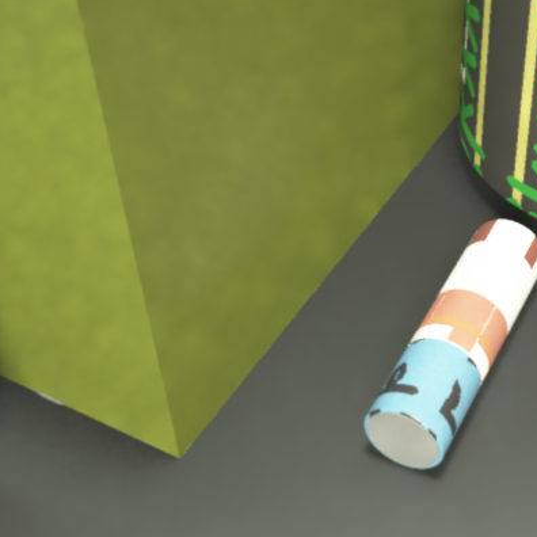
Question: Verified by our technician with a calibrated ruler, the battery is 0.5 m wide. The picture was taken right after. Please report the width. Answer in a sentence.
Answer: I think there's been a mix-up: it looks like 0.5 inches, not 0.5 m.

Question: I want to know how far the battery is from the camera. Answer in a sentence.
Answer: It's 7.7 inches away.

